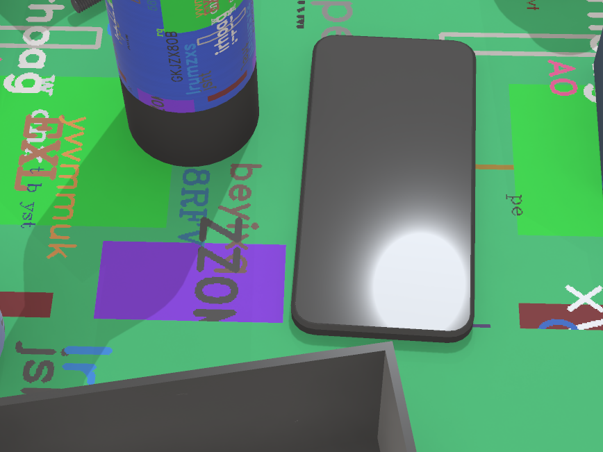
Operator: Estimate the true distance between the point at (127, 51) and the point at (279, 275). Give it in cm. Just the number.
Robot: 11.3
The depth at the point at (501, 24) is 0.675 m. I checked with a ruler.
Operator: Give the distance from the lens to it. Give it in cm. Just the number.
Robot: 67.5
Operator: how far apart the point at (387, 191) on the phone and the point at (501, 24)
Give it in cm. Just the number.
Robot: 11.6
